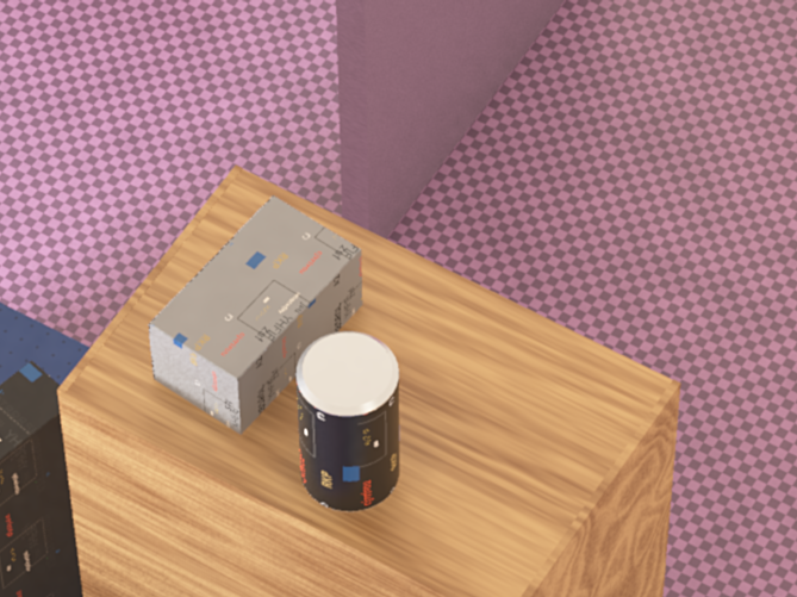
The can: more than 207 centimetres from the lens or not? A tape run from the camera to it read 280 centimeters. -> yes
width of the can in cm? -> 6 centimetres
